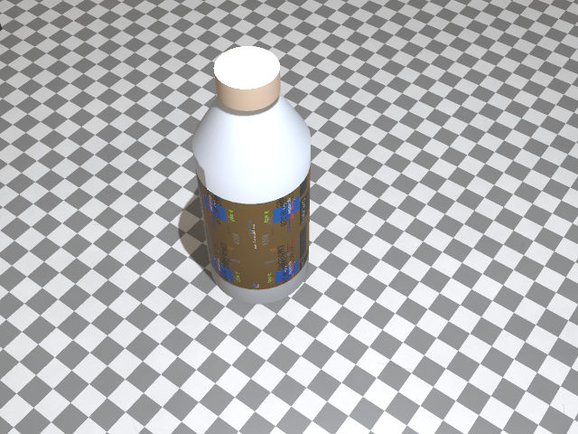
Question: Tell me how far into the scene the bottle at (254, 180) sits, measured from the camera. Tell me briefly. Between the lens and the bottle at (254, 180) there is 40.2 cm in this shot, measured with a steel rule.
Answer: Depth: 40.2 cm.

